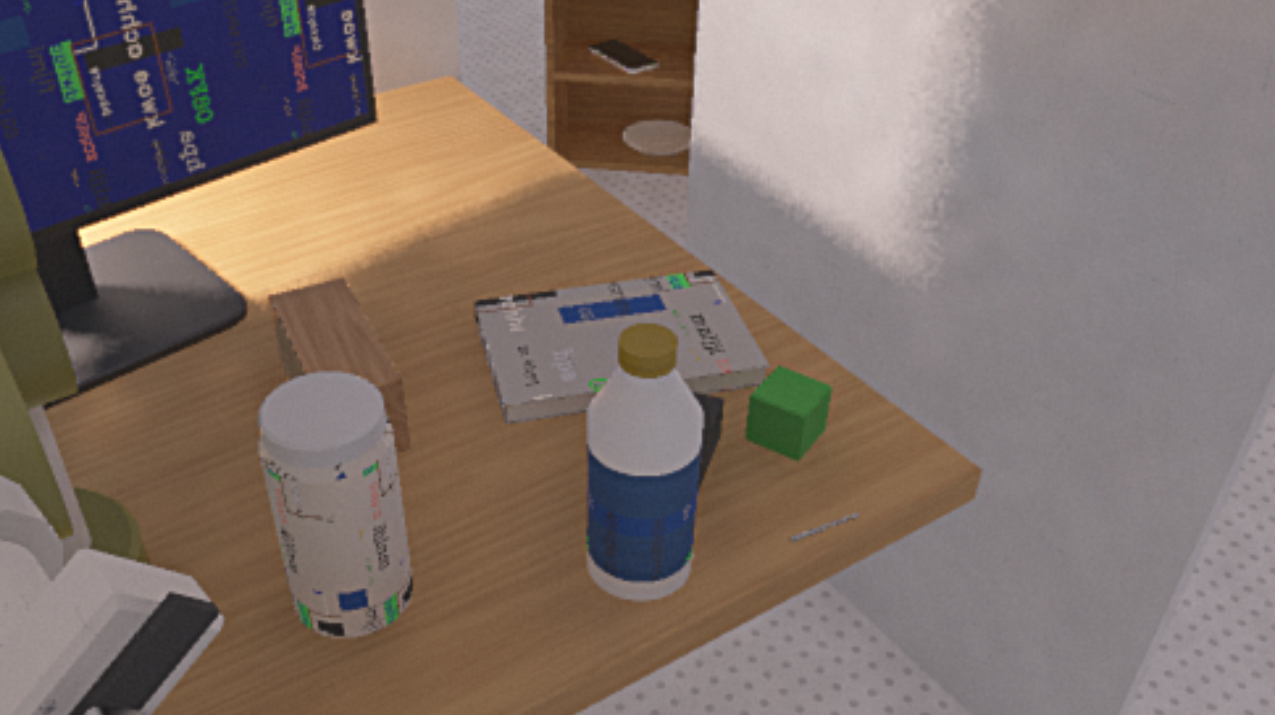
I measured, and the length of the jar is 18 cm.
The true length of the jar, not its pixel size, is 18 cm.
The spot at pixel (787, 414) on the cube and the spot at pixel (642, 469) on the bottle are 20.9 cm apart.
